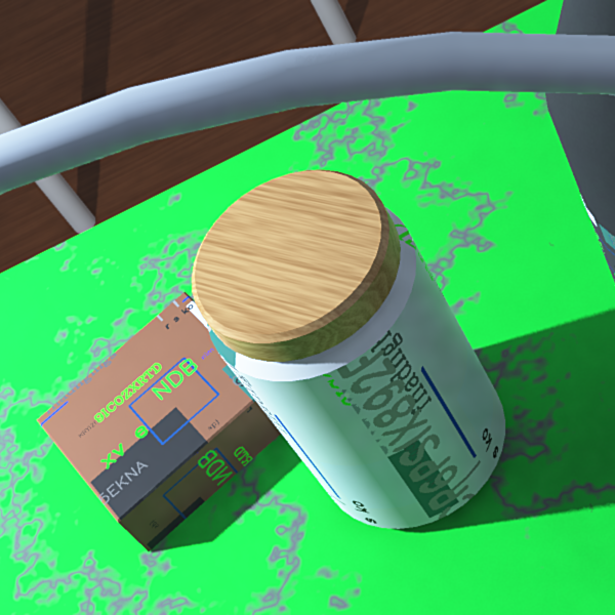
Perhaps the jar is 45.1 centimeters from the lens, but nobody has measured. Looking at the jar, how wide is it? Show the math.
Distance from the camera ~ 51.8 cm
Endpoints: (268, 415), (437, 284)
Size in pixels = sqrt((437 - 268)**2 + (415 - 284)**2) = 214 px
Focal length ~ 1530 px
True size = distance from the camera * size in pixels / focal length = 51.8 * 214 / 1530 = 7.2 cm
